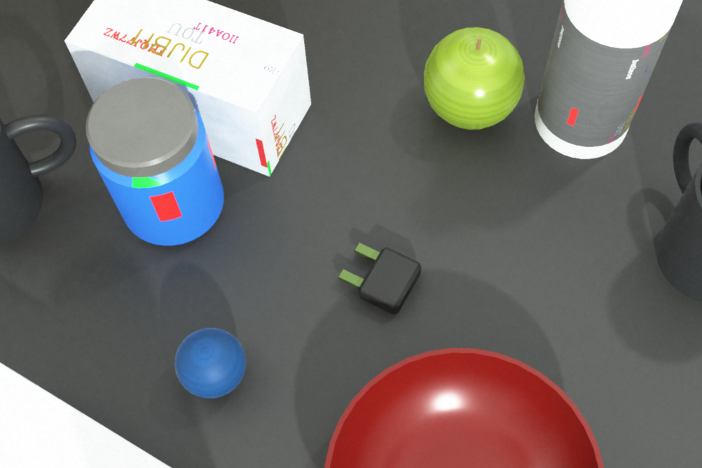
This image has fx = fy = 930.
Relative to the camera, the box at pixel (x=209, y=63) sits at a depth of 59.4 centimetres.
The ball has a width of 4.1 centimetres.
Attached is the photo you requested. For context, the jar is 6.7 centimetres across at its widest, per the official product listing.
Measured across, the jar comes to 6.7 centimetres.
